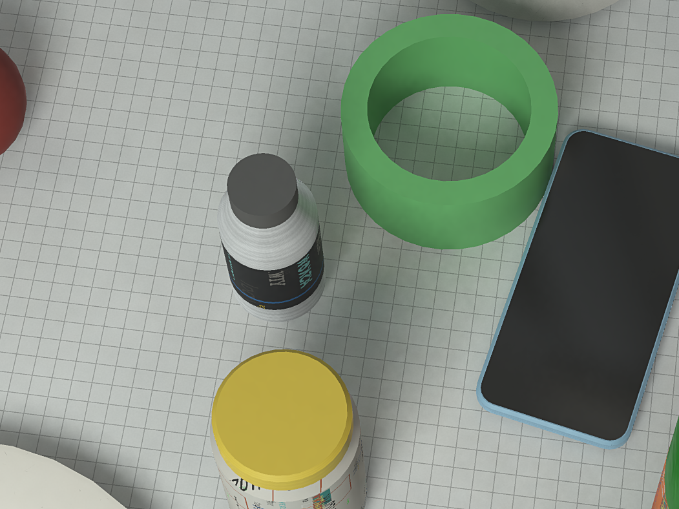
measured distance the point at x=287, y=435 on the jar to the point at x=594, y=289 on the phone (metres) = 0.197
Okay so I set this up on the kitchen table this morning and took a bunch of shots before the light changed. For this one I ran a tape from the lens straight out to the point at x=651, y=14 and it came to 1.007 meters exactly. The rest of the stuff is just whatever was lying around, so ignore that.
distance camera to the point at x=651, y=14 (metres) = 1.007
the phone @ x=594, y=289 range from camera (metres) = 0.941
